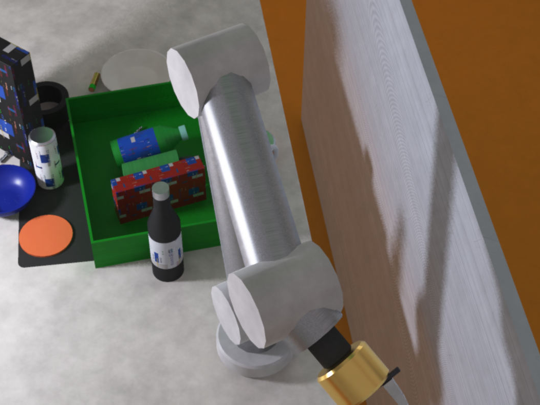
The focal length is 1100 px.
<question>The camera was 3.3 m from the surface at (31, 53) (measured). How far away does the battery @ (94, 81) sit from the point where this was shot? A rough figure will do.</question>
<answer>approx. 3.2 m</answer>
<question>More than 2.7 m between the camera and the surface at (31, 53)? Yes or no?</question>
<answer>yes</answer>
